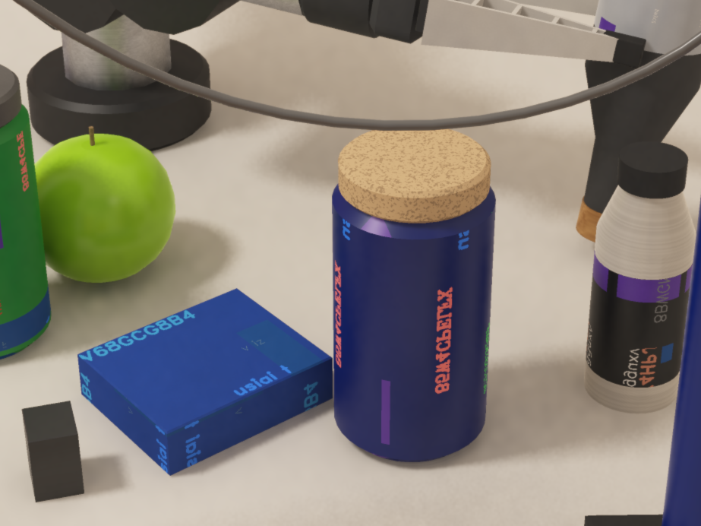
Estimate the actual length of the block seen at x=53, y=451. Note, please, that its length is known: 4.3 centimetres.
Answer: 4.3 centimetres
